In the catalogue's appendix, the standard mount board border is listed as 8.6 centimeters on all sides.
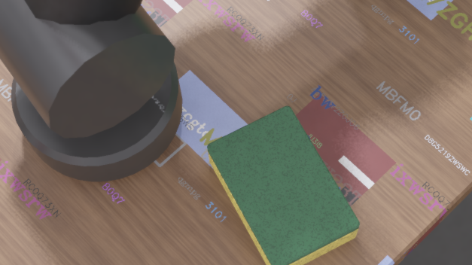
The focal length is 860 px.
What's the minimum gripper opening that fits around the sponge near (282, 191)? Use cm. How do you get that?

Distance from the camera ~ 52.2 cm
Endpoints: (238, 214), (325, 166)
Span in pixels = sqrt((325 - 238)**2 + (214 - 166)**2) = 99 px
Physical span = distance from the camera * span in pixels / focal length = 52.2 * 99 / 860 = 6.0 cm
